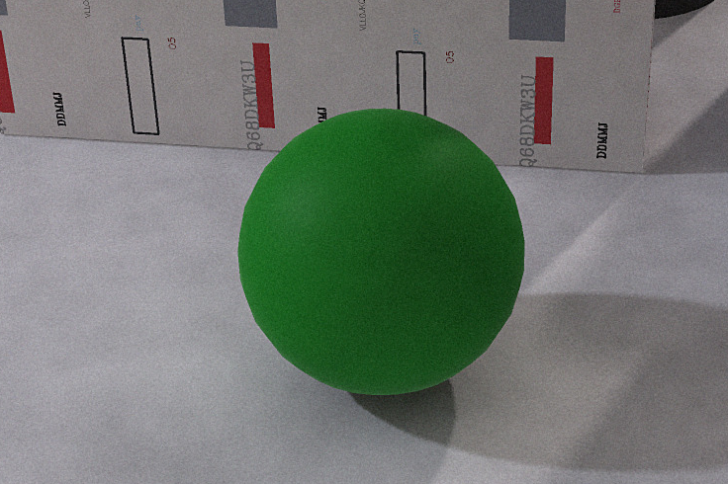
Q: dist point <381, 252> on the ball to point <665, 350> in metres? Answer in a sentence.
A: Going straight from point <381, 252> on the ball to point <665, 350> covers 0.091 m.
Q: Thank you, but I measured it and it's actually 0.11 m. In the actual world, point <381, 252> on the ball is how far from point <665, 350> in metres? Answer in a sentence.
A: Measured point to point, point <381, 252> on the ball and point <665, 350> are 0.11 m apart.
